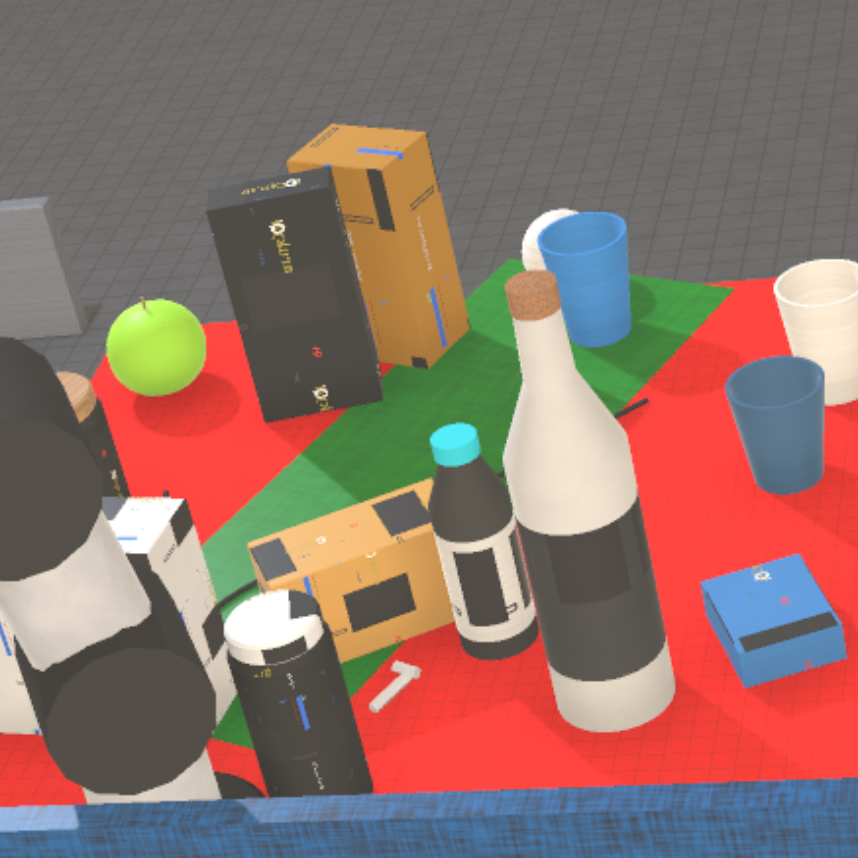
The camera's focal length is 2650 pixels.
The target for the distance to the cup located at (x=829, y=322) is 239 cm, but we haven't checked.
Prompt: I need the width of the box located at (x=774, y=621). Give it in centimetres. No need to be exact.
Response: 7 cm

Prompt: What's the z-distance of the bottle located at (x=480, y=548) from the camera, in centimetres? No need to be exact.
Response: 169 cm

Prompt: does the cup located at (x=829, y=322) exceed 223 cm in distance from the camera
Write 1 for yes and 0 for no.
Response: 0

